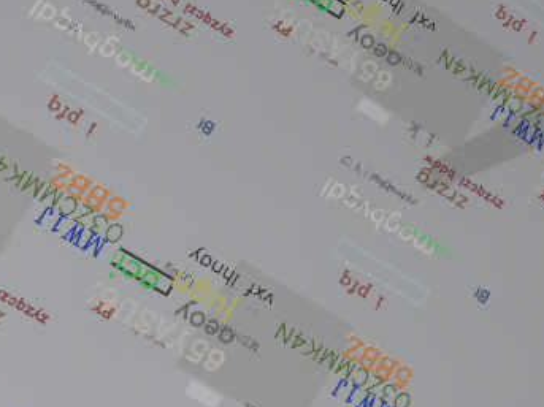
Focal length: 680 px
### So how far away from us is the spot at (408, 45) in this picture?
Somewhere near 18.2cm.

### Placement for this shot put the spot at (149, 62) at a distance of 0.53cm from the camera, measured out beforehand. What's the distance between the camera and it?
0.53cm can't be right. It looks like about 17.7cm.

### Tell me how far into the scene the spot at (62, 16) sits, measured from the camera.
Maybe 17.7cm.

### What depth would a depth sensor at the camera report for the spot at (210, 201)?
17.5cm.

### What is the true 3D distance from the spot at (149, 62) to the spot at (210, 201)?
~3.8cm

